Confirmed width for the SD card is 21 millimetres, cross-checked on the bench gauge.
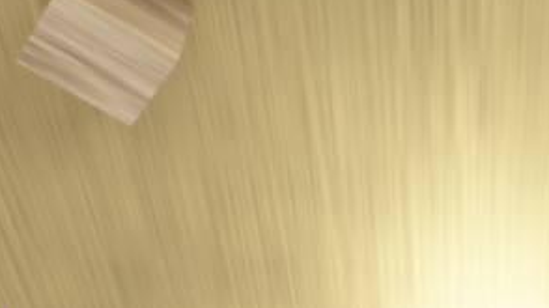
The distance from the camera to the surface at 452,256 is 381 millimetres.
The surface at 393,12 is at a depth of 318 millimetres.
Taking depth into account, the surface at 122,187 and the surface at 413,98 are 120 millimetres apart.
